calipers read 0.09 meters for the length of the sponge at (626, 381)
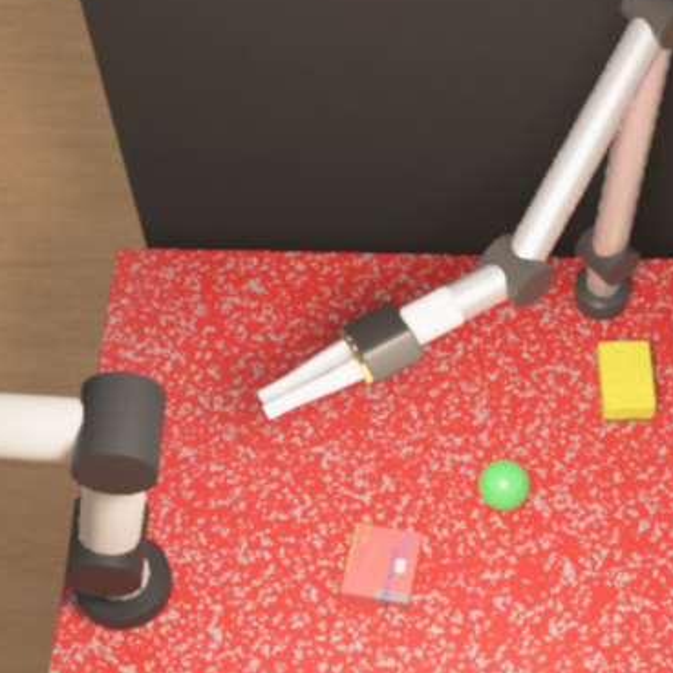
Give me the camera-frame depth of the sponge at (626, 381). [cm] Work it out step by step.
Physical size ≈ 9.0 cm, as given
Edges: (622, 342), (629, 419)
Size in pixels = √((629 - 622)² + (419 - 342)²) = 77 px
Focal length ≈ 1610 px
Depth = focal length × physical size / size in pixels = 1610 × 9.0 / 77 = 188.2 cm
